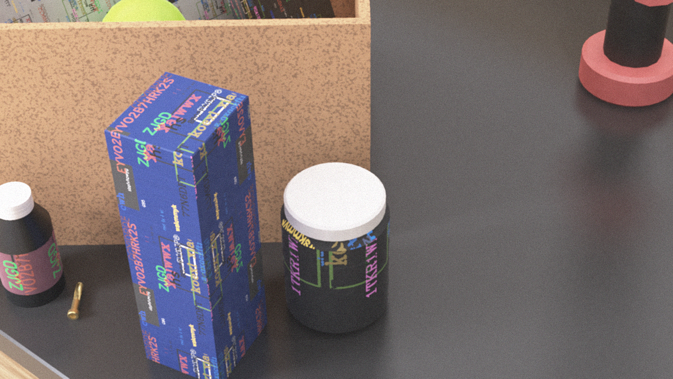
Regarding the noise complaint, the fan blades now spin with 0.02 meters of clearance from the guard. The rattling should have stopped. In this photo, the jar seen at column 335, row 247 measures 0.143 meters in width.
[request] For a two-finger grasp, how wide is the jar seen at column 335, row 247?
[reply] 0.143 meters
